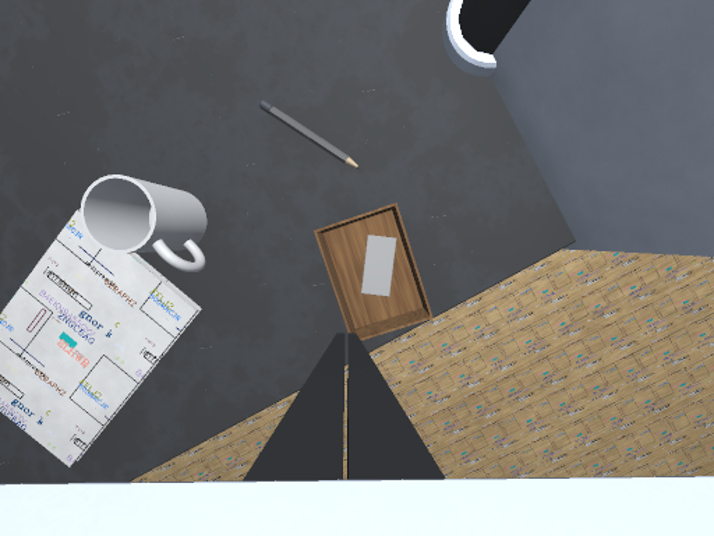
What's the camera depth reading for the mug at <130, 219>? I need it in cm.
32.5 centimetres
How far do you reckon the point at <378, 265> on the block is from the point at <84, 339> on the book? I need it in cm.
34.3 centimetres
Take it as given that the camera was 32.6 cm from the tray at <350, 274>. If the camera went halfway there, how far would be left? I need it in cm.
16.3 centimetres
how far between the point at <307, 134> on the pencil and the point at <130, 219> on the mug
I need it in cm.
18.8 centimetres
